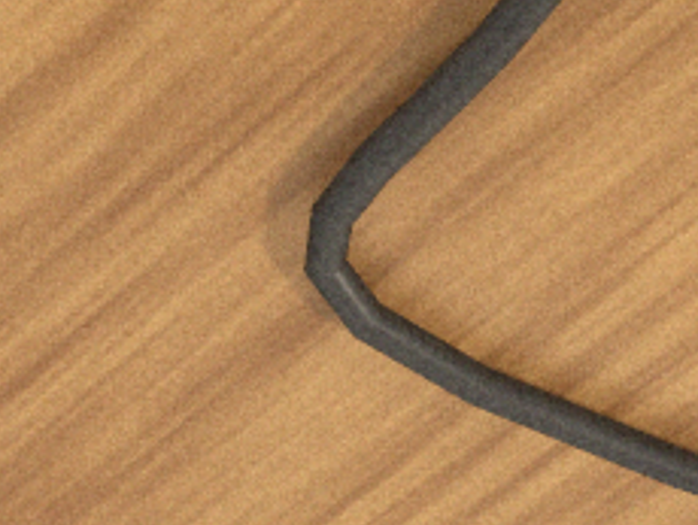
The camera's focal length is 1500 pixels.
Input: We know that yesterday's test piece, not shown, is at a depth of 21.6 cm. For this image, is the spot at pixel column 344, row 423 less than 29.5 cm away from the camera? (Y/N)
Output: Y
